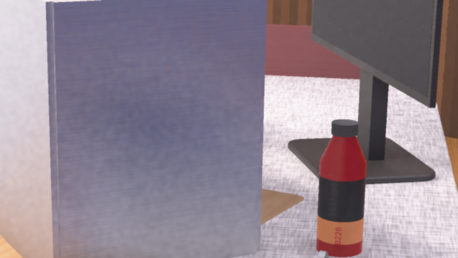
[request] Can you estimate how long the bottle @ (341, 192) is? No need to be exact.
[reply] approx. 6 inches
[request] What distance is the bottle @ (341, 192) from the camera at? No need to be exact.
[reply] approx. 44 inches
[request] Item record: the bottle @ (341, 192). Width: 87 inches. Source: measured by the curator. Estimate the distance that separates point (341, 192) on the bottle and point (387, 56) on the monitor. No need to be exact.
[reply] approx. 12 inches
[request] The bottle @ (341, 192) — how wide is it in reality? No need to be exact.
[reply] Roughly 2 inches. The 87 inches figure must have the wrong number or unit.
